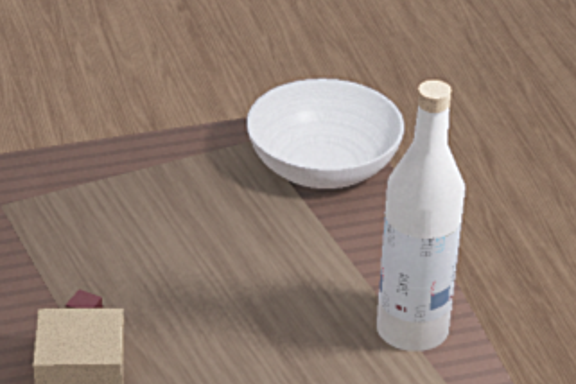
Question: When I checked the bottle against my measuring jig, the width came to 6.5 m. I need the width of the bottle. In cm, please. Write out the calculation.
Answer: 6.5 m can't be right, so I'll go by the picture.
Depth ≈ 179.8 cm
Edges: (386, 211), (459, 219)
Span in the image = √((459 - 386)² + (219 - 211)²) = 73 px
Focal length ≈ 1820 px
Real span = depth × span in the image / focal length = 179.8 × 73 / 1820 = 7.2 cm
